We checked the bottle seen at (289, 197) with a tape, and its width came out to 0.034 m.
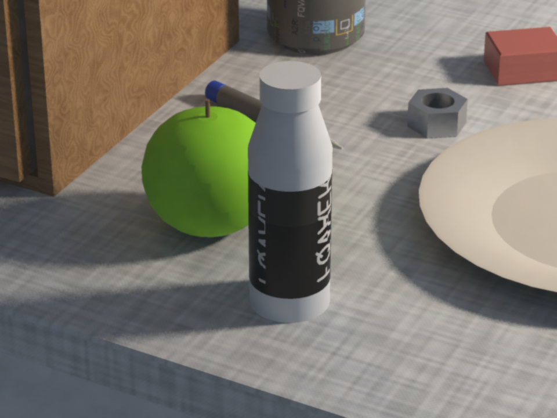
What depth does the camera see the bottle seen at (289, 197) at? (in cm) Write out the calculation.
Real size ≈ 3.4 cm (given)
Edge pixels: (248, 191), (331, 191)
Size in the image = 331 - 248 = 83 px
Focal length ≈ 1790 px
Depth = focal length * real size / size in the image = 1790 * 3.4 / 83 = 73.3 cm
